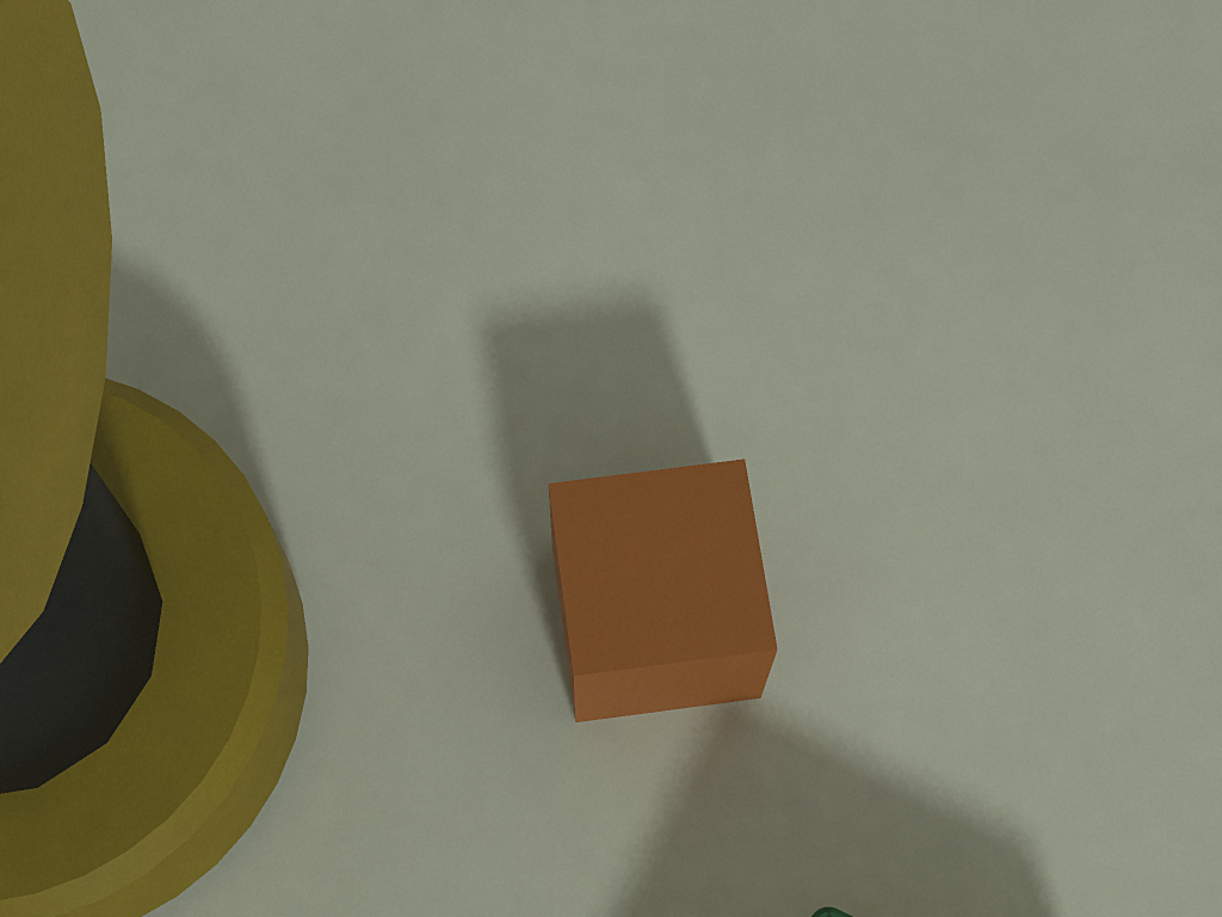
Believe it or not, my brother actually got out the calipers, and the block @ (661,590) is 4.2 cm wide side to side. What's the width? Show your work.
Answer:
True size = 4.2 cm (given)
No estimate is needed, so the answer is 4.2 cm.
